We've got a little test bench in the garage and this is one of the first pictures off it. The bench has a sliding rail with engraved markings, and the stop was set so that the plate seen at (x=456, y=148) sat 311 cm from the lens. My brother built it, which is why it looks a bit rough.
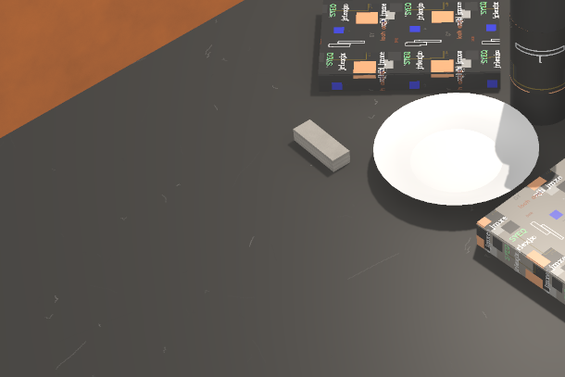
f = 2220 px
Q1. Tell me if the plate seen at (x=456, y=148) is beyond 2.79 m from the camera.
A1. Yes.

